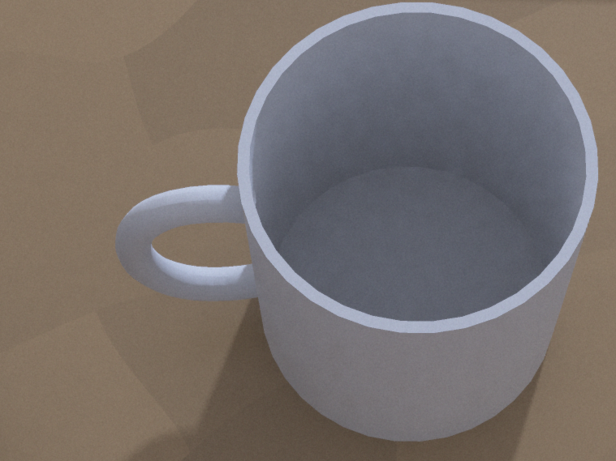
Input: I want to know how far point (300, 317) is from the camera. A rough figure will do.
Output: That's 45 centimetres.
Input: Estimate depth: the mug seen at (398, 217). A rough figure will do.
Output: 55 centimetres, roughly.
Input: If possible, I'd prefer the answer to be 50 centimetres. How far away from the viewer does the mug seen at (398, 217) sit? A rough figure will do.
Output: Around 55 centimetres.
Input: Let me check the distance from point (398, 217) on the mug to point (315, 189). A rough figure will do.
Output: They're about 3 centimetres apart.
